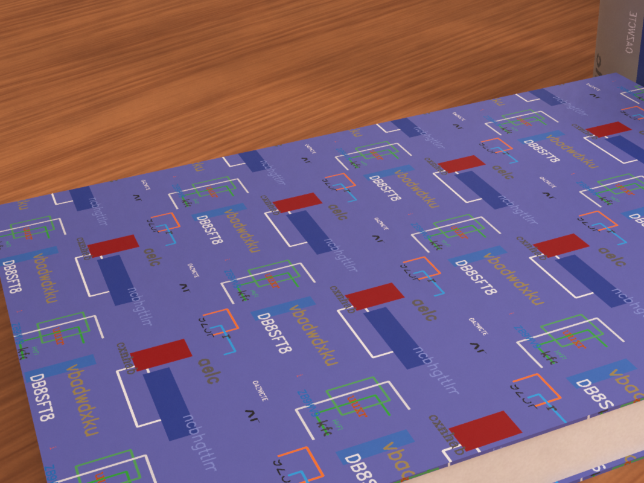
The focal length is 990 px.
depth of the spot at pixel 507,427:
21.2 centimeters.
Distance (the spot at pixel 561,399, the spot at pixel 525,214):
8.4 centimeters.
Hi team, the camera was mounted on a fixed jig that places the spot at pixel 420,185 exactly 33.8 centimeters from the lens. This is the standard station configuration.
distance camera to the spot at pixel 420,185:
33.8 centimeters.
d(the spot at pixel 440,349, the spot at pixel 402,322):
1.6 centimeters.
